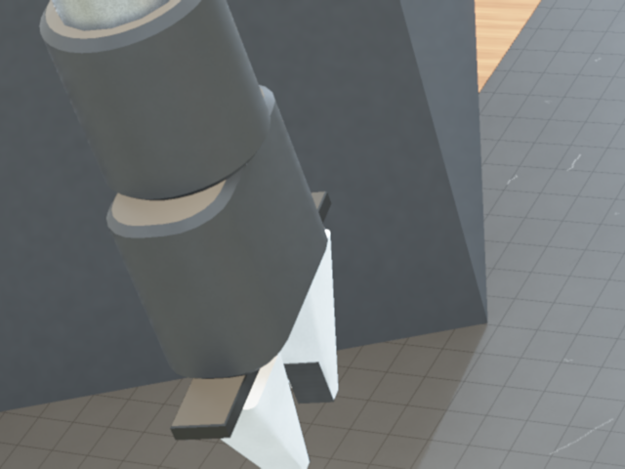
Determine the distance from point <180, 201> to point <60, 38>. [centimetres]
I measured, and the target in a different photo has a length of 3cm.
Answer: approx. 6cm
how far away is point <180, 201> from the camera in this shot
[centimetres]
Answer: approx. 80cm
